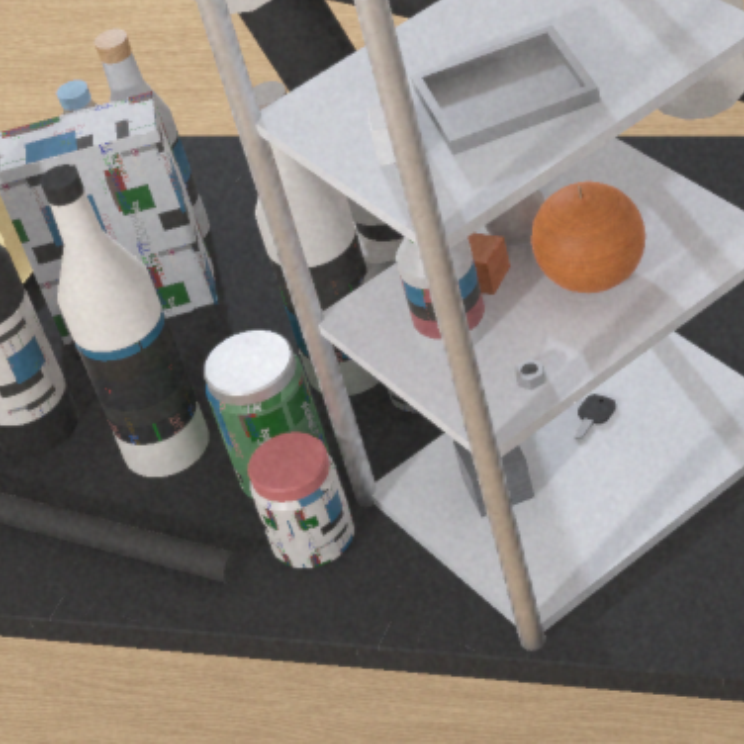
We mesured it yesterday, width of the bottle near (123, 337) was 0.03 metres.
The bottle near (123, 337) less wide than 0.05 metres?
Yes.

